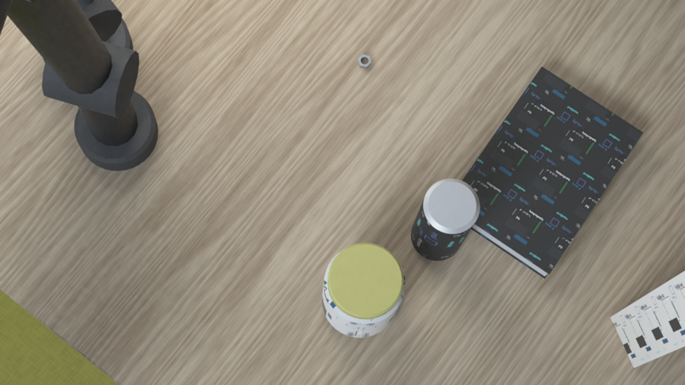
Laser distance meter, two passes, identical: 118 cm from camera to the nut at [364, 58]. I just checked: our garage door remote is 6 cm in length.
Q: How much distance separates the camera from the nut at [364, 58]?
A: 118 cm
